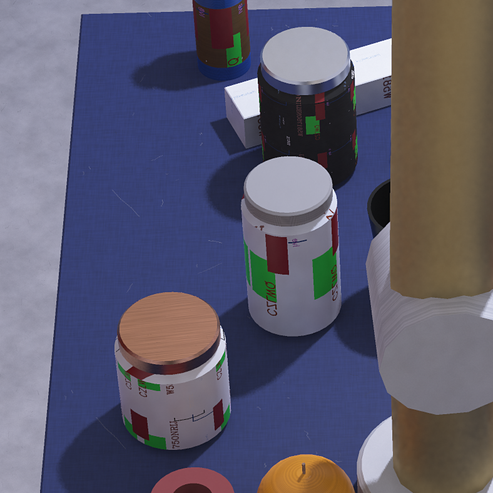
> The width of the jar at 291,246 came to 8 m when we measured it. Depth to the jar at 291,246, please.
243 cm
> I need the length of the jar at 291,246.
15 cm
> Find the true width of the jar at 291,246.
About 8 cm, going by the photo. Is 8 m a typo?
